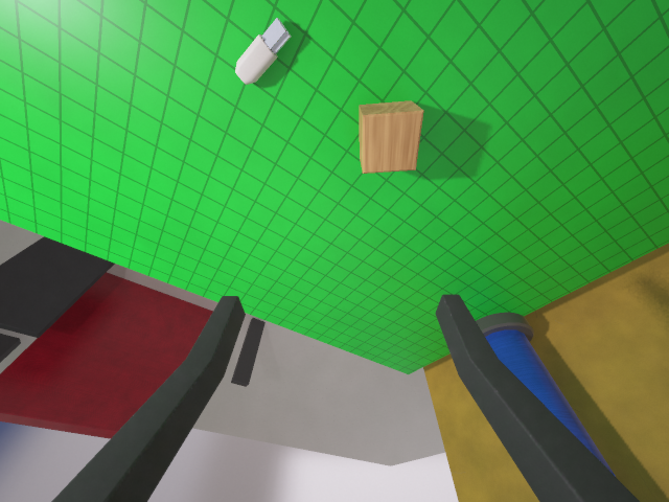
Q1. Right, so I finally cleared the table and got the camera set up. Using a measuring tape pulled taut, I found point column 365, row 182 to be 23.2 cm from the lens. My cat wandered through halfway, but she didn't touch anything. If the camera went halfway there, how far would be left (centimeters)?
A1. 11.6 cm

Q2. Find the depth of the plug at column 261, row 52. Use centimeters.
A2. 16.3 cm

